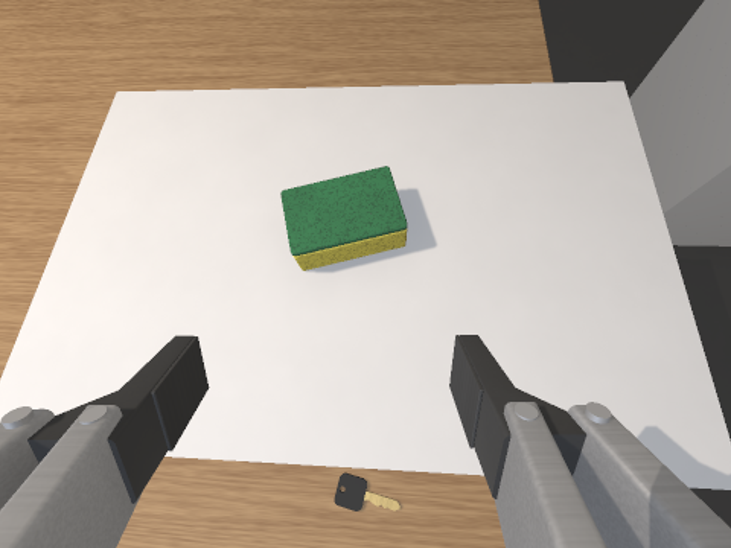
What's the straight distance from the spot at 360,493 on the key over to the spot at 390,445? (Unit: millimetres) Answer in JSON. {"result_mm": 39}
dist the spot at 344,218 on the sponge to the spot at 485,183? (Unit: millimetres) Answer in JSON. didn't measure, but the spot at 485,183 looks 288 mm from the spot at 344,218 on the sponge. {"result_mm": 149}
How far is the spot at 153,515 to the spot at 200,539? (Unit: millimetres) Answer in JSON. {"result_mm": 41}
